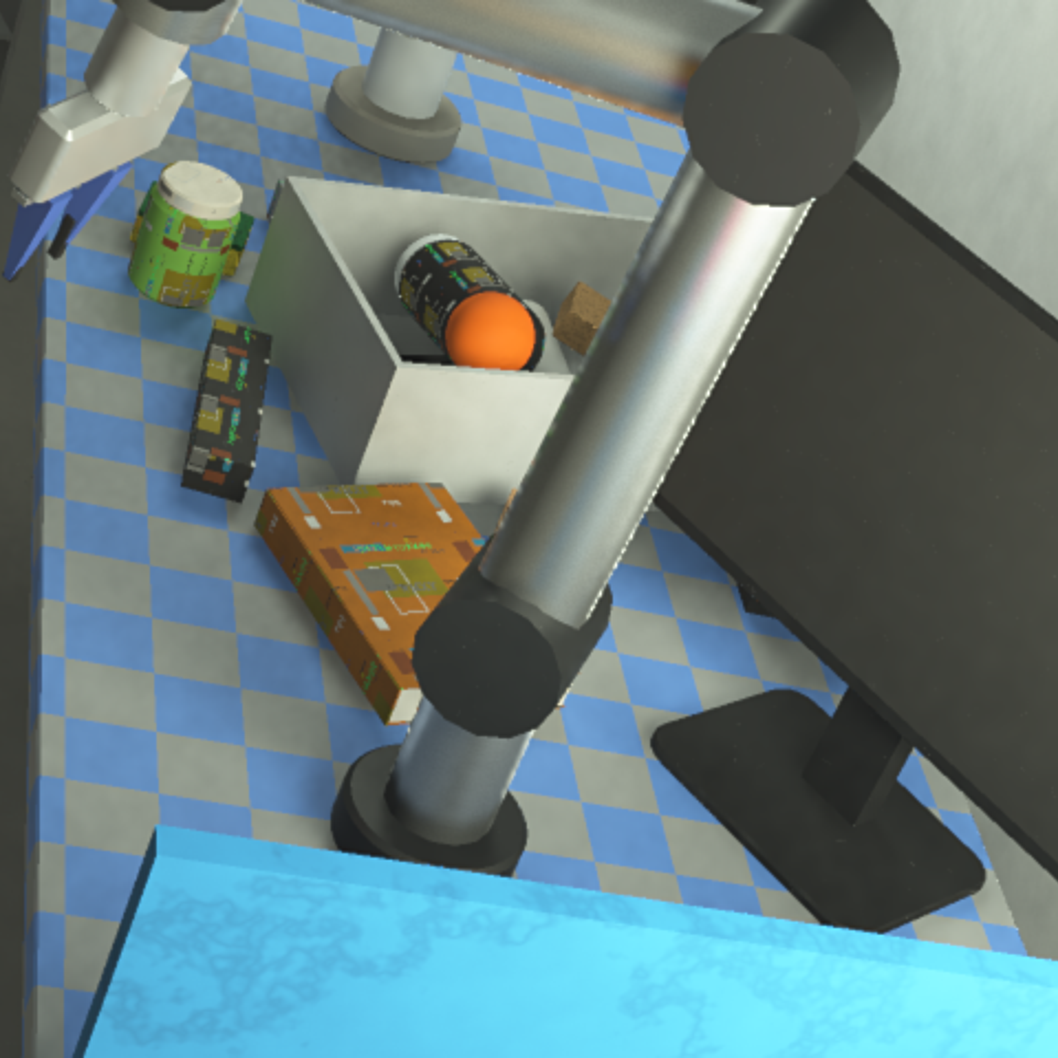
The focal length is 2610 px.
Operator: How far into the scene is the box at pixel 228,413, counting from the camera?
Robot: It's 1.92 metres away.
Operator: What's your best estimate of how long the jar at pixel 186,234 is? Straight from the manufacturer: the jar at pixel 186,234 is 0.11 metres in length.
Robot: It's 0.11 metres long.
